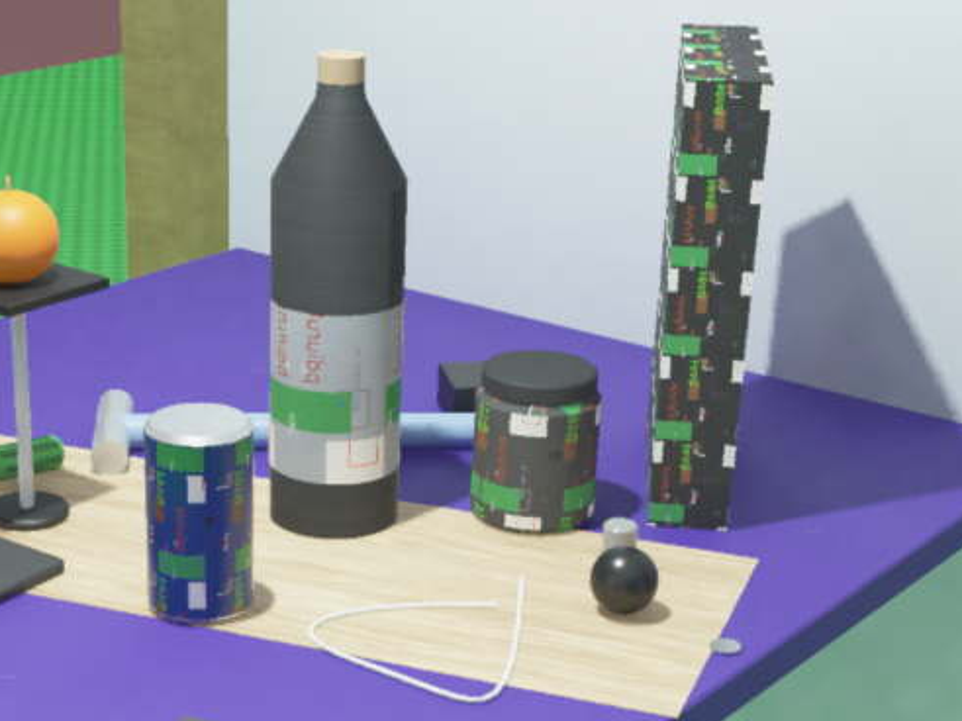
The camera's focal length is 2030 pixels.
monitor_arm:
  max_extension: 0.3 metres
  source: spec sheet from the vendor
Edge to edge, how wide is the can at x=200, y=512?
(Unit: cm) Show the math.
Depth: about 121.8 cm
Edges: (145, 514), (253, 514)
Apparent size = 253 - 145 = 108 px
Physical size = depth * apparent size / focal length = 121.8 * 108 / 2030 = 6.5 cm
